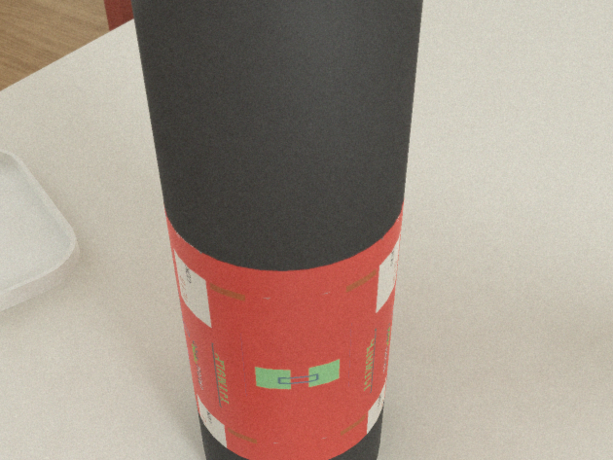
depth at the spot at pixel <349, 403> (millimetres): 315
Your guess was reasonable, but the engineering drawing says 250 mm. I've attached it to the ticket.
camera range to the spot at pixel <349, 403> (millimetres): 250
